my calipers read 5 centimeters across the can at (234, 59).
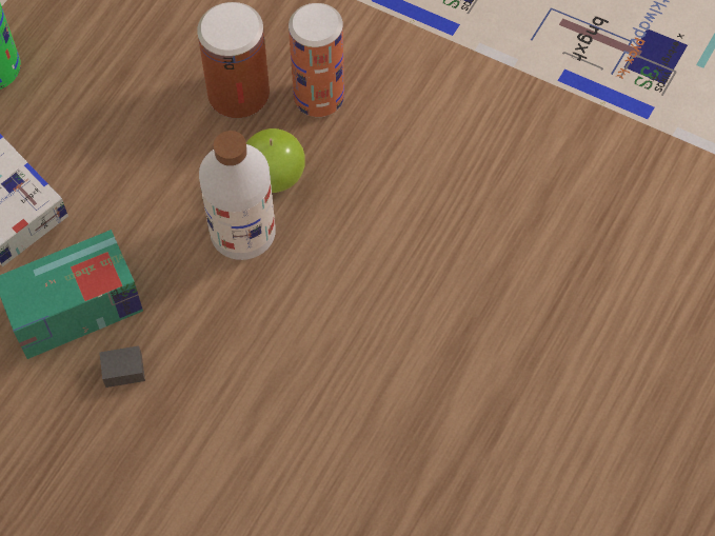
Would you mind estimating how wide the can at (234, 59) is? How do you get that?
True size ~ 5.0 cm, as given
So the width is 5.0 cm.
